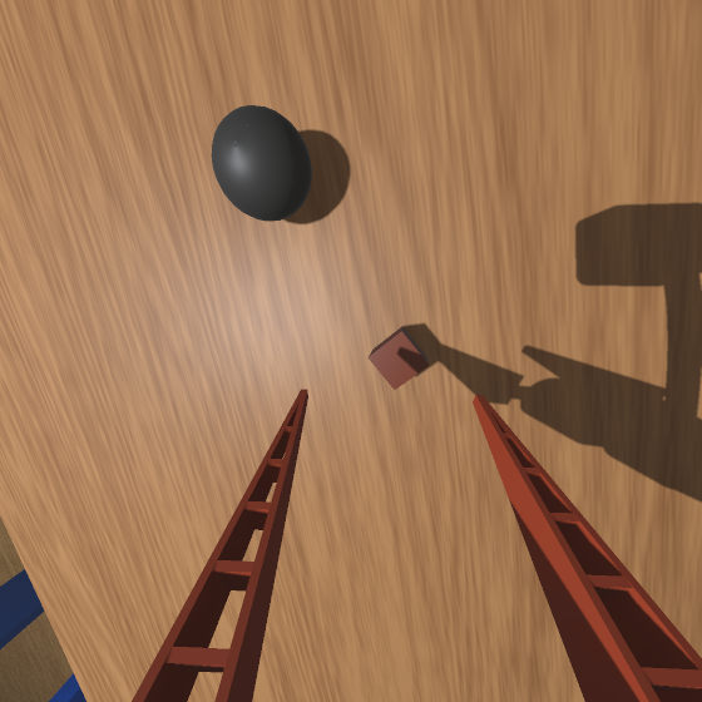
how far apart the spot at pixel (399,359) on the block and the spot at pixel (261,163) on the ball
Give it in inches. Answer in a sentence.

The segment joining the spot at pixel (399,359) on the block and the spot at pixel (261,163) on the ball has a length of 5.7 in.

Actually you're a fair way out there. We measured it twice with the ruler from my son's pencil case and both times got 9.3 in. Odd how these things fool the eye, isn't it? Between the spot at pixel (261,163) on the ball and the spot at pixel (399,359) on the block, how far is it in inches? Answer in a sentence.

The distance from the spot at pixel (399,359) on the block to the spot at pixel (261,163) on the ball is 9.3 in.

